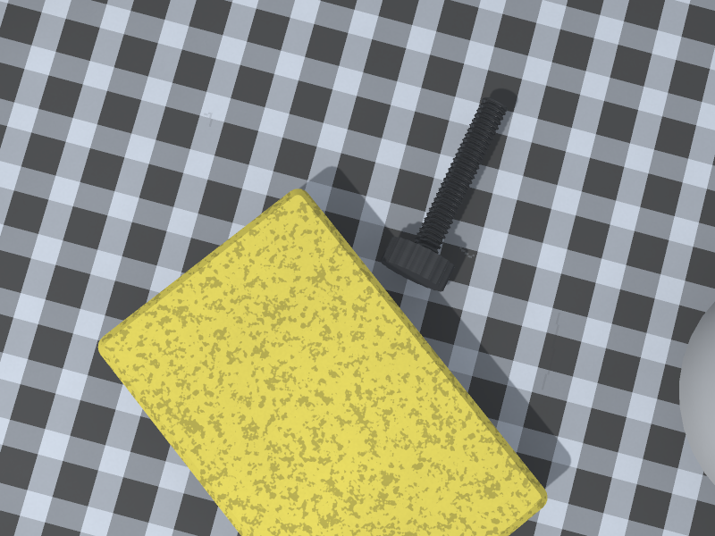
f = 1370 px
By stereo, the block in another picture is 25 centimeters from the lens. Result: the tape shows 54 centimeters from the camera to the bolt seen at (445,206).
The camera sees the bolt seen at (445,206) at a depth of 54 centimeters.
